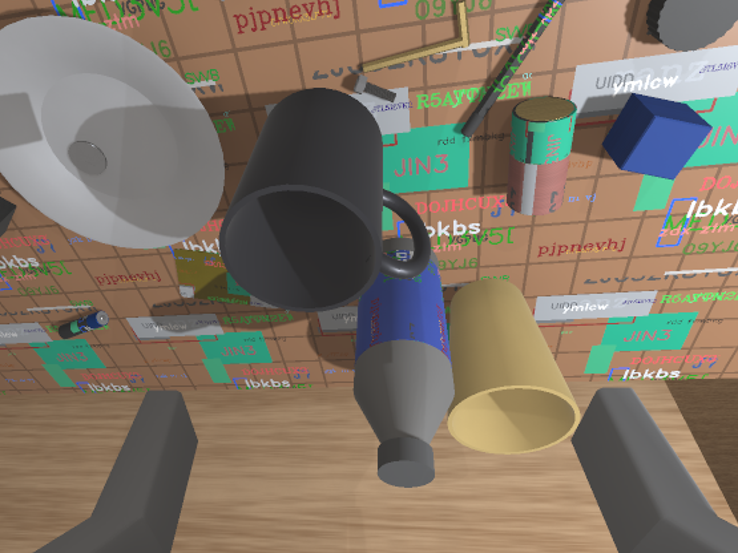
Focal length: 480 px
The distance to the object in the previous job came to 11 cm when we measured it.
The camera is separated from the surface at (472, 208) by 34 cm.
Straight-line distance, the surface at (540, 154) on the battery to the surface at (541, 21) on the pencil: 7 cm.
